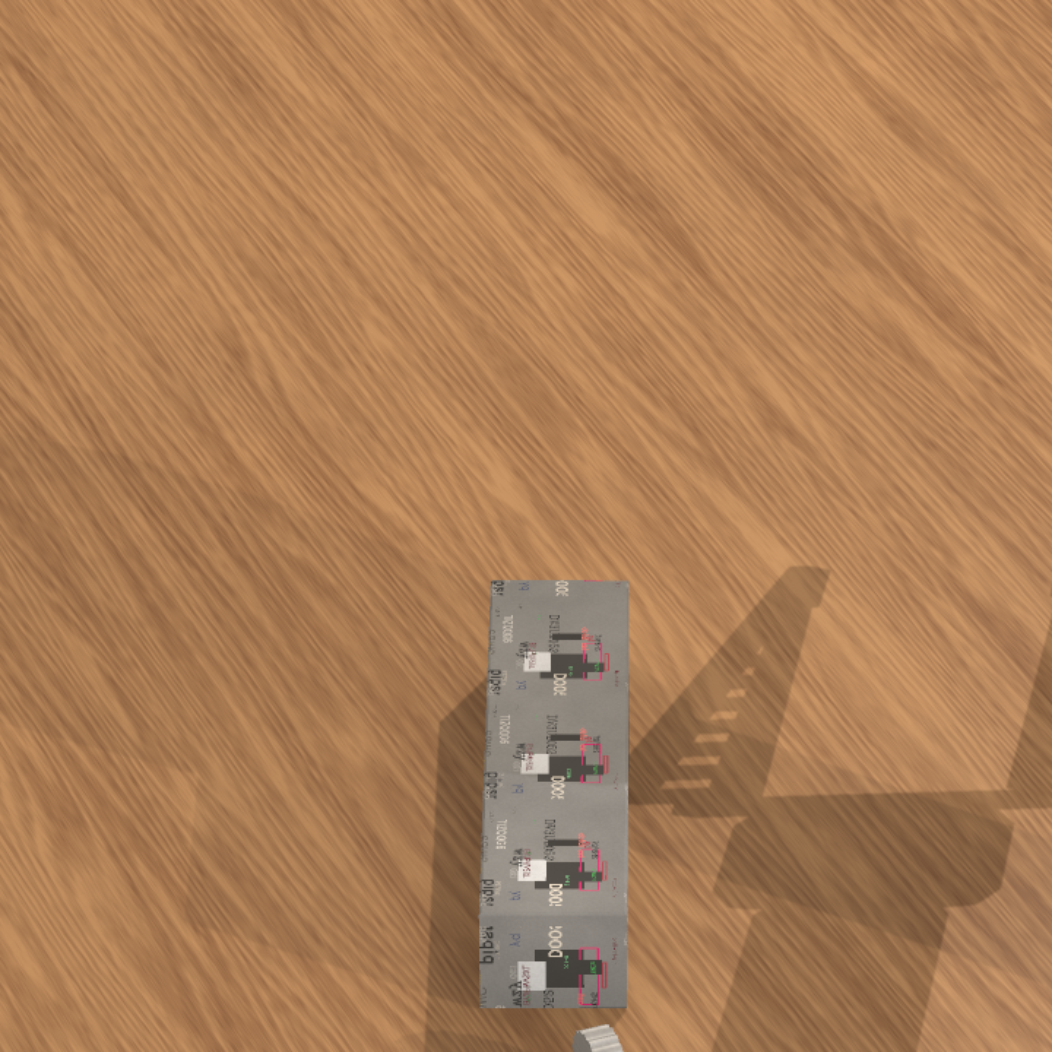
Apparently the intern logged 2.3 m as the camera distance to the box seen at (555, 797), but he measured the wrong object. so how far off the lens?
around 2.36 m
